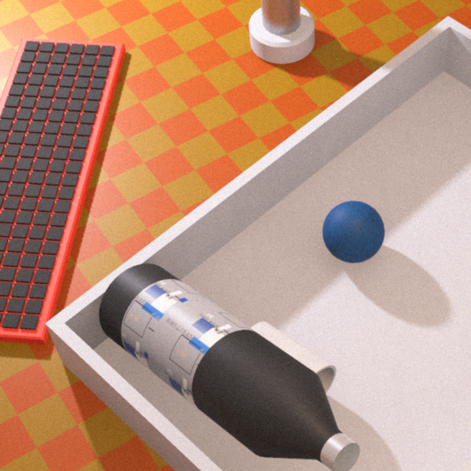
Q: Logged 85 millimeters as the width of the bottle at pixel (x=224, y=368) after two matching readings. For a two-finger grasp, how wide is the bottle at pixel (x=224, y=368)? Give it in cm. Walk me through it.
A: Actual size ≈ 8.5 cm, as given
So the width is 8.5 cm.
